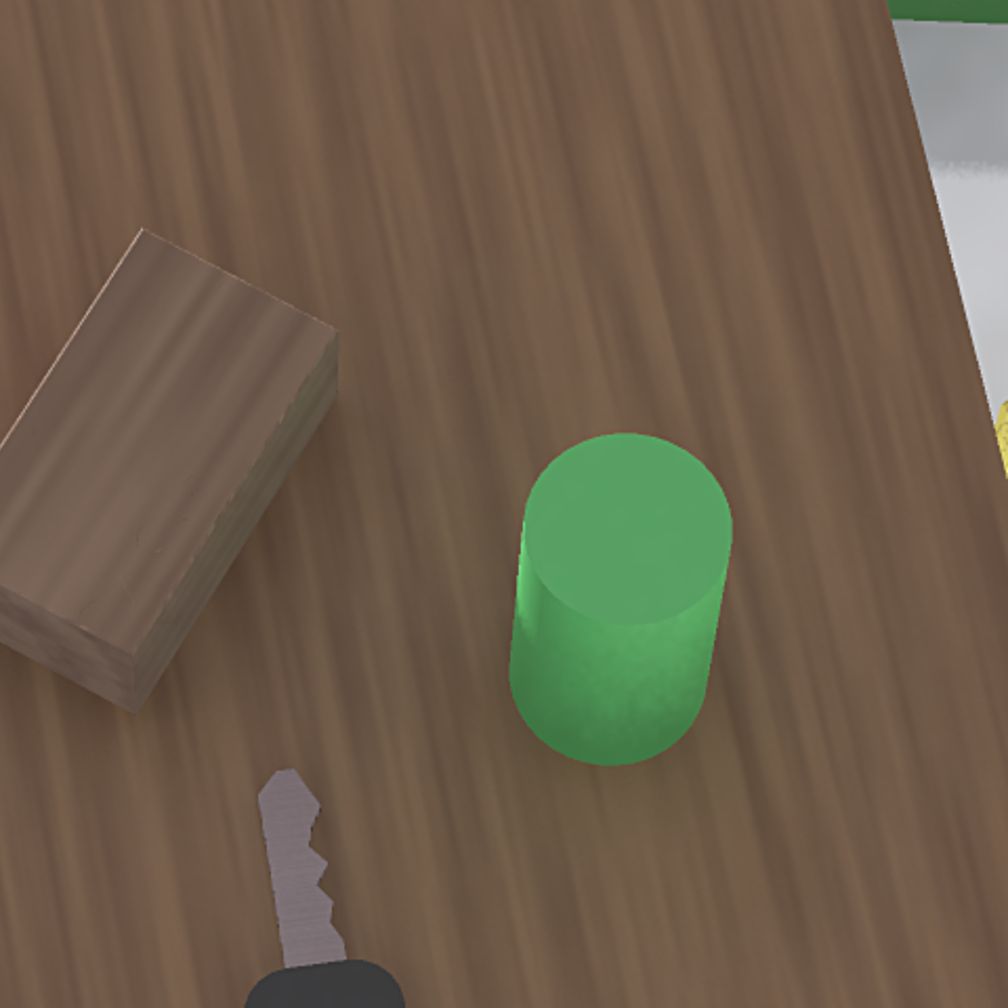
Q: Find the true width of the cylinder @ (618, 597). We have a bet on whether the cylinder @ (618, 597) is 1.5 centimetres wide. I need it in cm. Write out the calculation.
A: Depth ~ 81.3 cm
Edges: (518, 588), (718, 610)
Size in the image = sqrt((718 - 518)**2 + (610 - 588)**2) = 201 px
Focal length ~ 6230 px
True size = depth * size in the image / focal length = 81.3 * 201 / 6230 = 2.6 cm
